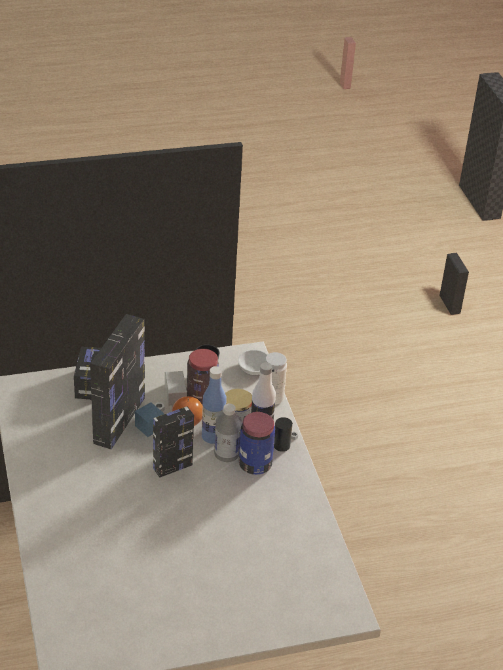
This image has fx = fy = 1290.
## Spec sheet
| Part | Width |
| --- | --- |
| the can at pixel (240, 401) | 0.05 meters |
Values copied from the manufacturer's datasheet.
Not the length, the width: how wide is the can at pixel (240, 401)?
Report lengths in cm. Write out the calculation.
Physical span ≈ 5.0 cm (your figure)
There's nothing to calculate: the width is 5.0 cm.
